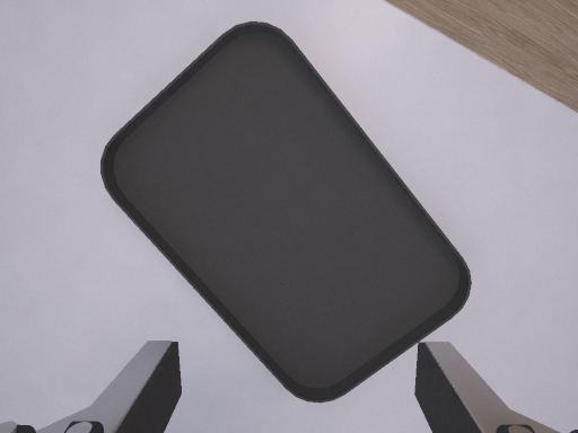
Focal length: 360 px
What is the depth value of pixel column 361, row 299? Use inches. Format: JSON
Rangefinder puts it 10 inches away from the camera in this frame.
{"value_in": 10}

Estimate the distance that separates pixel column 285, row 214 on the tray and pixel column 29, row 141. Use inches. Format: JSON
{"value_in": 7}

